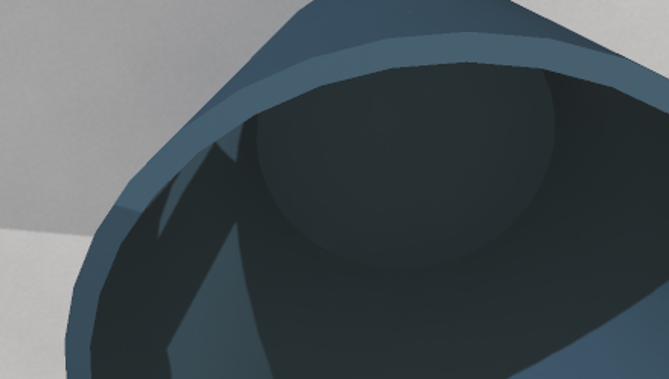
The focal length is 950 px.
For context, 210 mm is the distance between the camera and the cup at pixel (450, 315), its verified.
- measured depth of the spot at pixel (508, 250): 216 mm.
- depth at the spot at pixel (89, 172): 224 mm.
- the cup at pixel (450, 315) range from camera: 210 mm.
